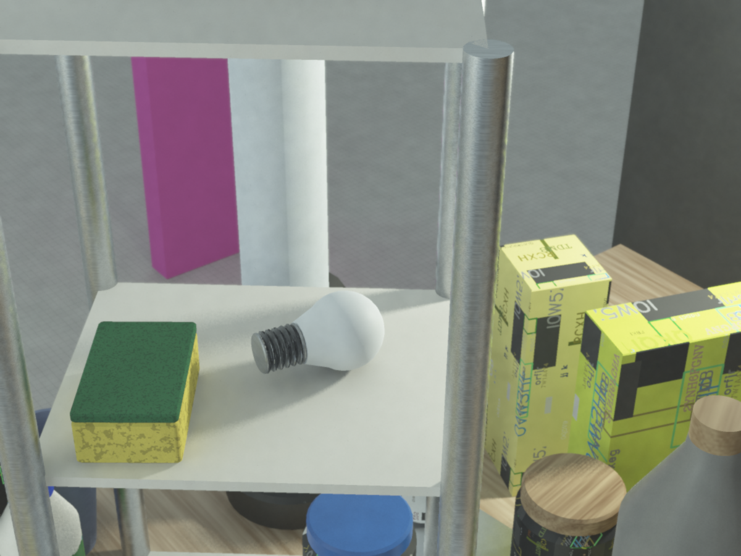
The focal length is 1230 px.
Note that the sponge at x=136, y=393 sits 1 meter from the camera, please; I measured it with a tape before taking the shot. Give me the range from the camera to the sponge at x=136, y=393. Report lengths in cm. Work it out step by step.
Depth = 100.0 cm (given)
No estimate is needed, so the answer is 100.0 cm.
